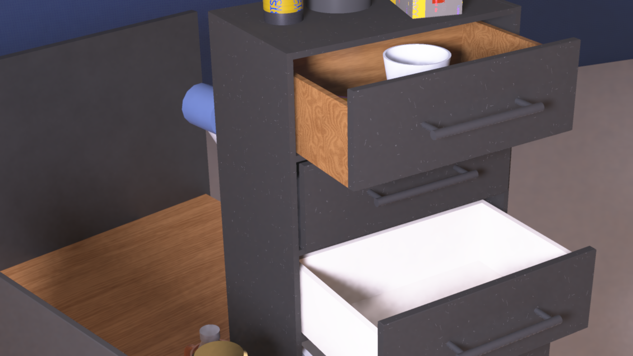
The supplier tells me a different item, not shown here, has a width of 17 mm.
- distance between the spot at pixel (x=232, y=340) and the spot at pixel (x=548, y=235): 2512 mm
